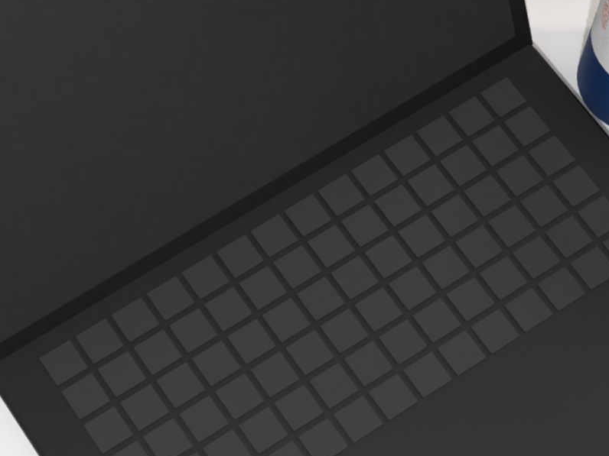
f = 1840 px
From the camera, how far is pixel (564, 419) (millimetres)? 823
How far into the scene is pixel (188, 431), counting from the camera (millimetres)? 814
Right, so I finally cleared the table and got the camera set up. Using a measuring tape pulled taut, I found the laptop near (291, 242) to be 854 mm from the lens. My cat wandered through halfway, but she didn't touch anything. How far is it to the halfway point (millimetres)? 427
